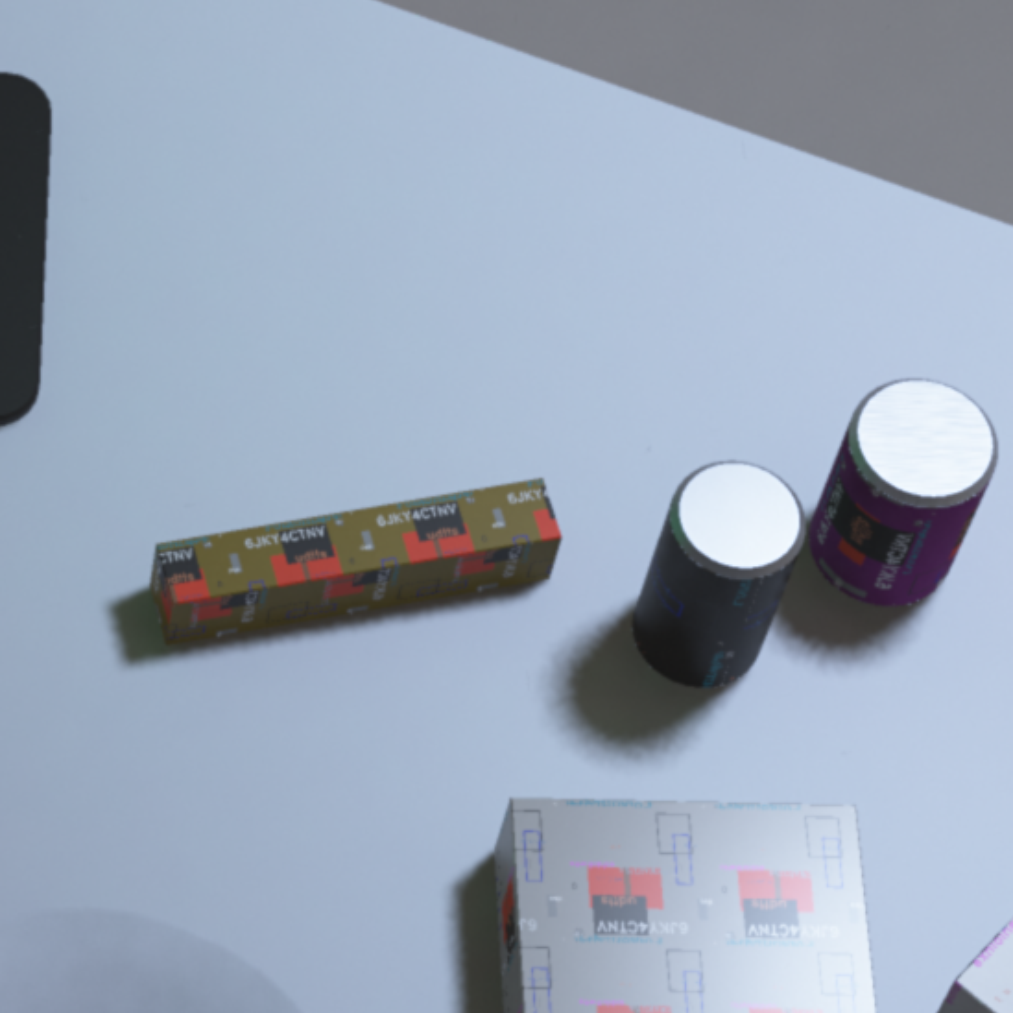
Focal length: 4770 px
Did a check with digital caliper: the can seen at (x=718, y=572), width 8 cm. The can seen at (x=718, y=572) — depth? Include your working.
Actual size = 8.0 cm (given)
Edges: (653, 552), (781, 596)
Size in pixels = √((781 - 653)² + (596 - 552)²) = 135 px
Distance = focal length × actual size / size in pixels = 4770 × 8.0 / 135 = 282.7 cm
